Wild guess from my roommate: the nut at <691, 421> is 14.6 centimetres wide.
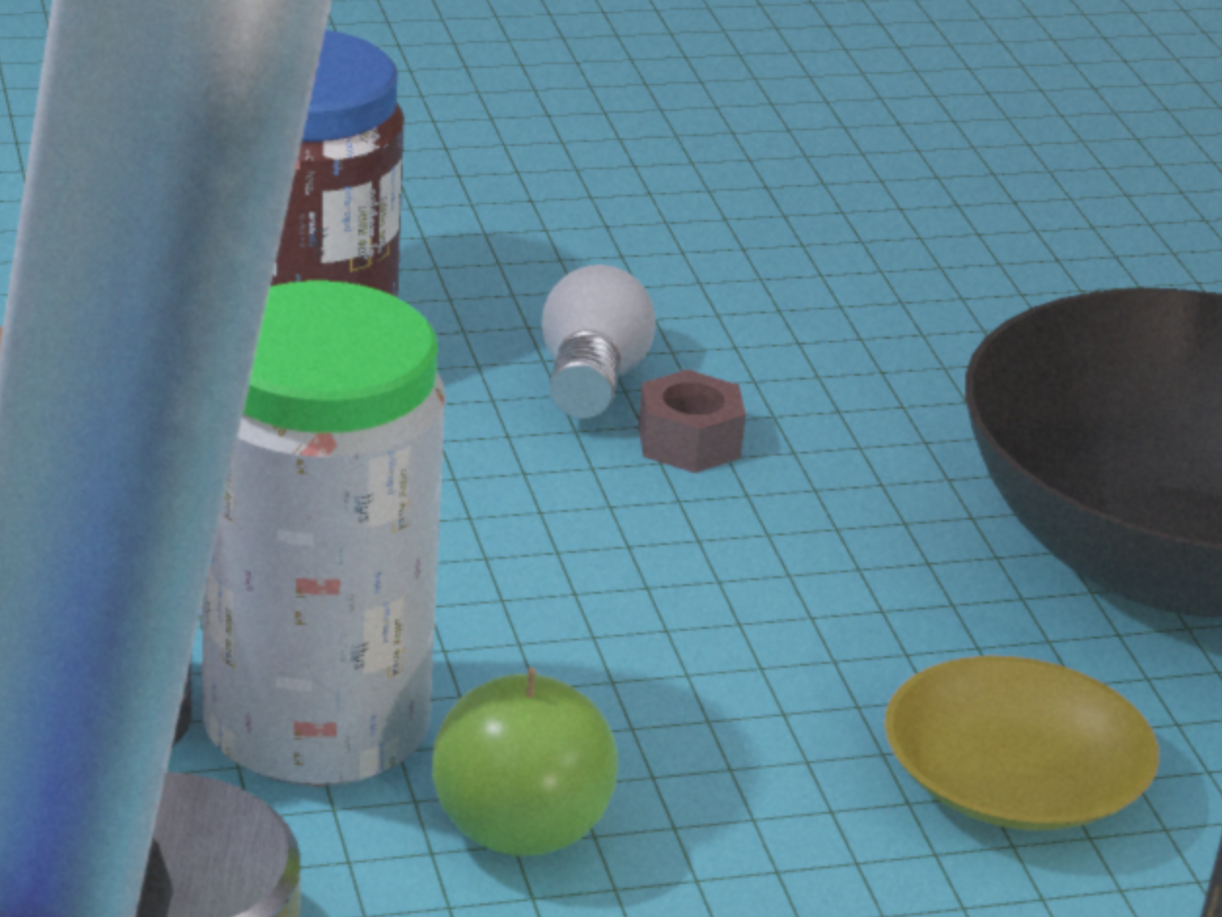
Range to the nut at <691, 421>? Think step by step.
Physical size ≈ 4.1 cm
Opposite edges: (639, 421), (744, 421)
Apparent size = 744 - 639 = 105 px
Focal length ≈ 2990 px
Depth = focal length * physical size / apparent size = 2990 * 4.1 / 105 = 116.8 cm
